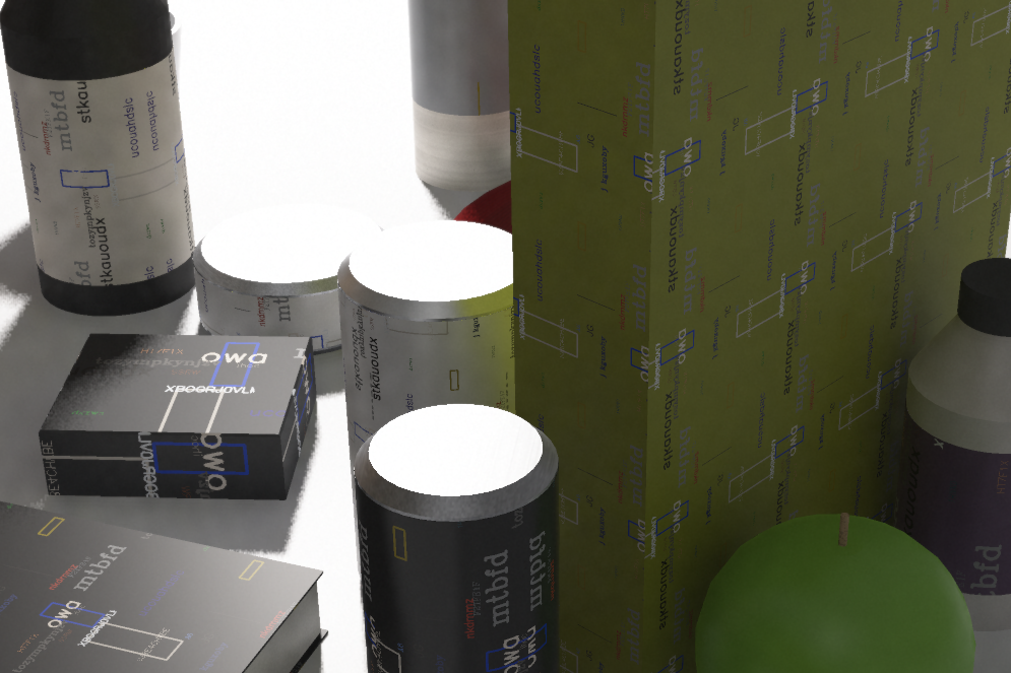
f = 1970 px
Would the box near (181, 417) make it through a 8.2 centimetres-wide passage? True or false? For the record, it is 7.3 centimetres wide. True
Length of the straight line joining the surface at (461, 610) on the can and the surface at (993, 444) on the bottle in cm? 15.5 centimetres
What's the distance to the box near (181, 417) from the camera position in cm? 54.5 centimetres
